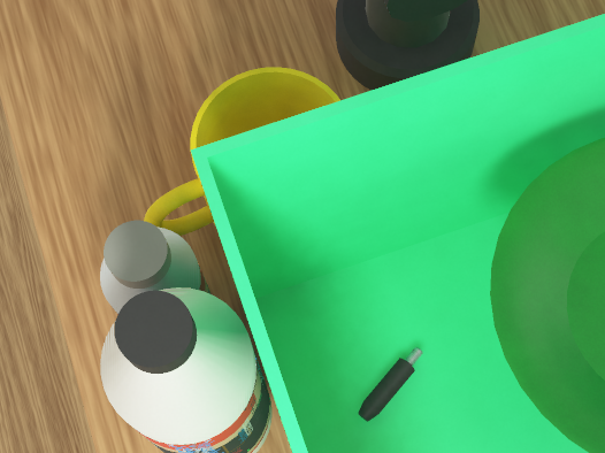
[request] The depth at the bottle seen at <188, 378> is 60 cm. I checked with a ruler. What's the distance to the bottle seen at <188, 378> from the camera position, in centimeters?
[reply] 60
